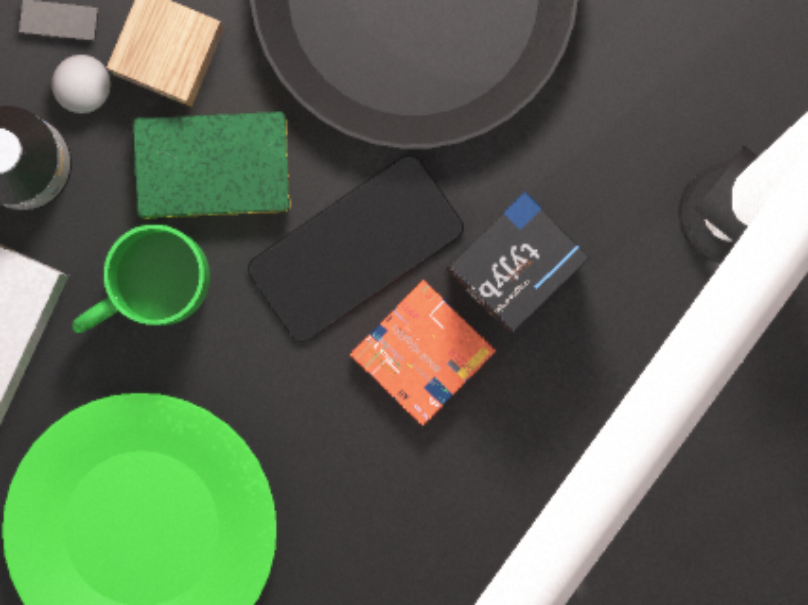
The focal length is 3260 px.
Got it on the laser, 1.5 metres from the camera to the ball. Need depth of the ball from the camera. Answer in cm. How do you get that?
Depth ≈ 150.0 cm (given)
Answer: 150.0 cm
